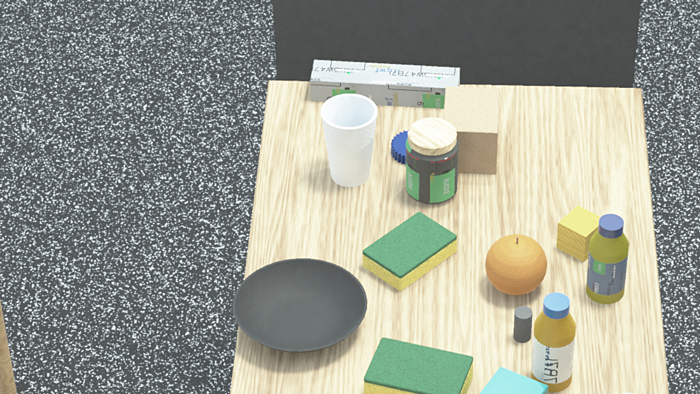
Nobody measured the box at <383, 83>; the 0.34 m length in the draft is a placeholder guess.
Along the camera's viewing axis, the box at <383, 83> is 2.8 m out.
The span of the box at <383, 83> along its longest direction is 0.18 m.
